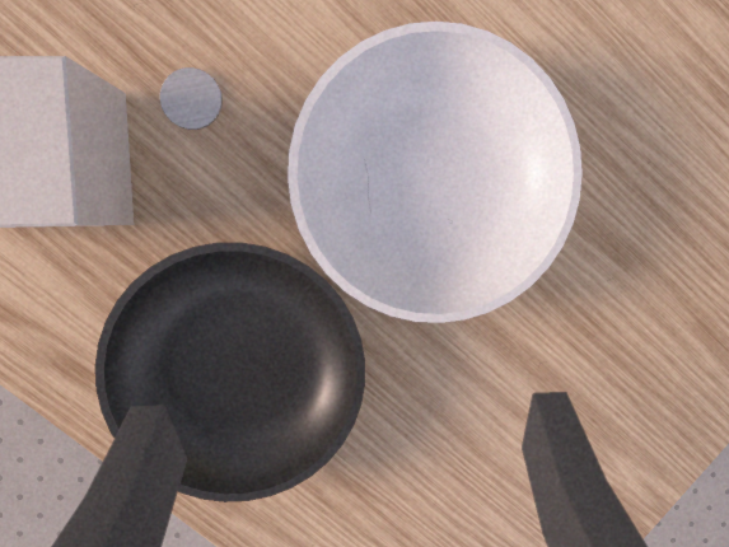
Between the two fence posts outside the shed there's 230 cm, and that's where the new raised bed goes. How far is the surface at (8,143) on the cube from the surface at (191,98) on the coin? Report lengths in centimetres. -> ~6.3 cm.
